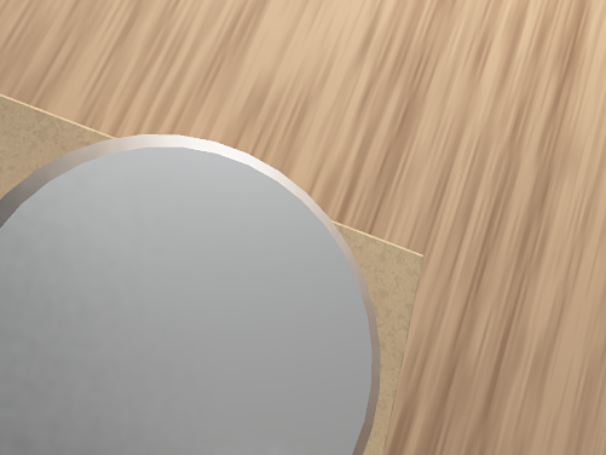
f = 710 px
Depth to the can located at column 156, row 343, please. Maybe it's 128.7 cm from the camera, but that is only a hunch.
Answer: 12.6 cm
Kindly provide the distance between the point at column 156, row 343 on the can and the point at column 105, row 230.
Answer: 2.2 cm
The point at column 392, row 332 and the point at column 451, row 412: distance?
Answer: 10.5 cm
